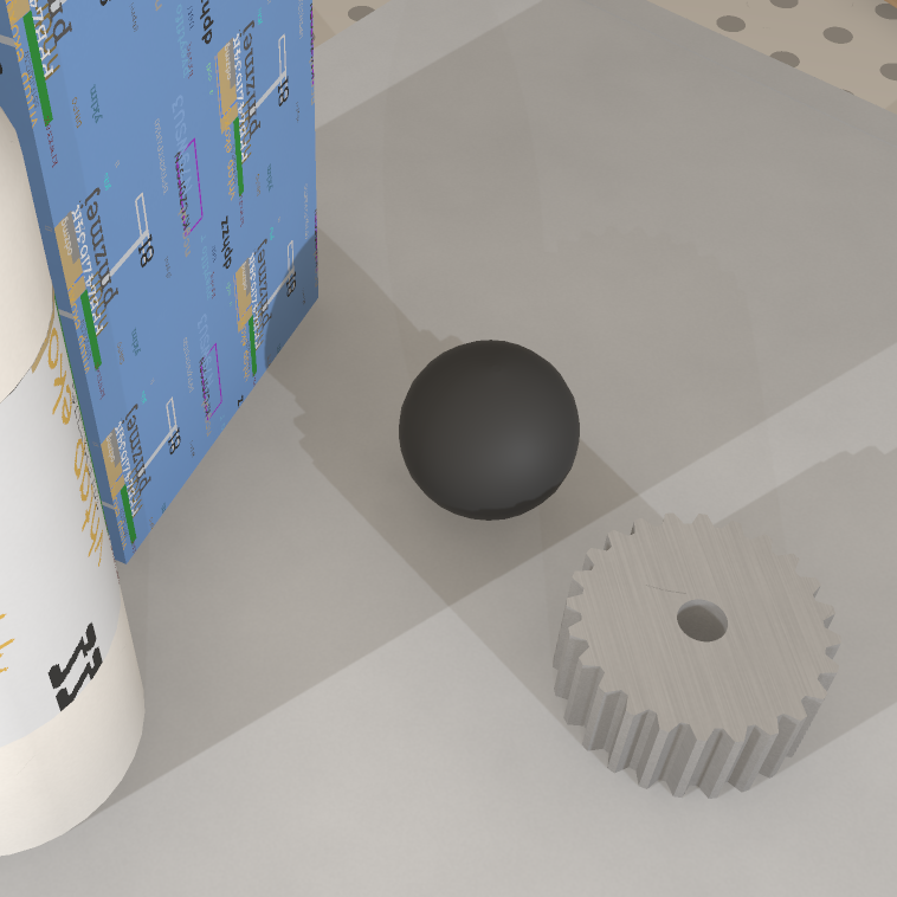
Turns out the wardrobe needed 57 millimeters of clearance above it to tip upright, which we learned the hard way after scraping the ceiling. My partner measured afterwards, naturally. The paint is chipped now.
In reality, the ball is 38 millimeters wide.
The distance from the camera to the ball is 284 millimeters.
